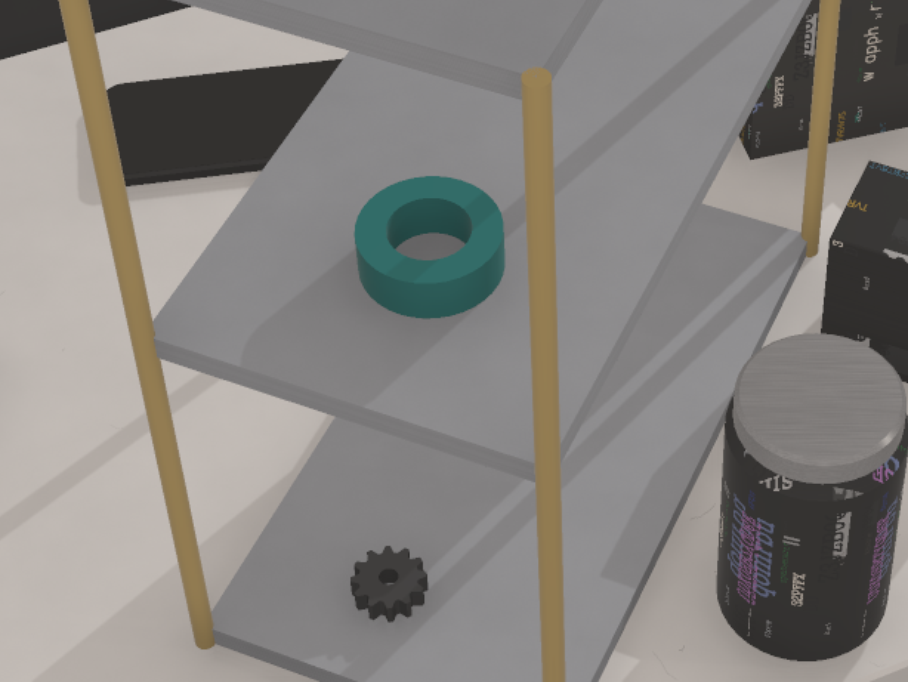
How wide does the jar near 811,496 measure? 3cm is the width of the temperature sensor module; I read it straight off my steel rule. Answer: Approx. 7.1cm
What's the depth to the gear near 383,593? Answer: Approx. 102.3cm
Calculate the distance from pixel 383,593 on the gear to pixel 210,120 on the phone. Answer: Approx. 32cm
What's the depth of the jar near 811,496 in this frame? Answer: Approx. 94.1cm
